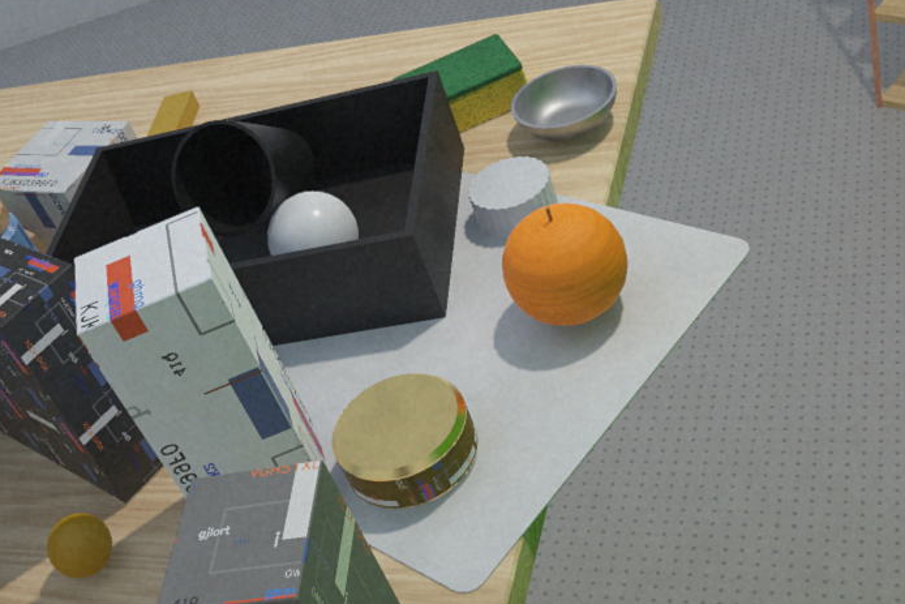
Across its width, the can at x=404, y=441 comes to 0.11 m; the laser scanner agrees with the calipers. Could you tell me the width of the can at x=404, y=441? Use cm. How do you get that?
True span ≈ 11.0 cm (given)
Answer: 11.0 cm
